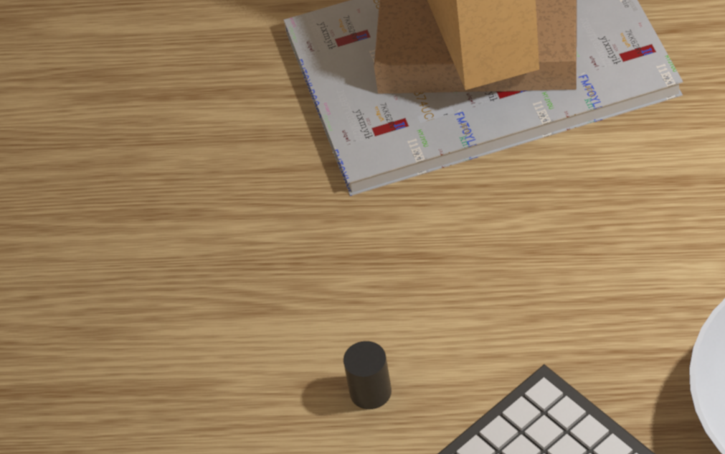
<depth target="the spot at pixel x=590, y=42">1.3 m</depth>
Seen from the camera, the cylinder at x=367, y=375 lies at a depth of 1.1 m.
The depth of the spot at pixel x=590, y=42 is 1.3 m.
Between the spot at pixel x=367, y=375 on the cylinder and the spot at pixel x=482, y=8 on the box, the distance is 0.2 m.
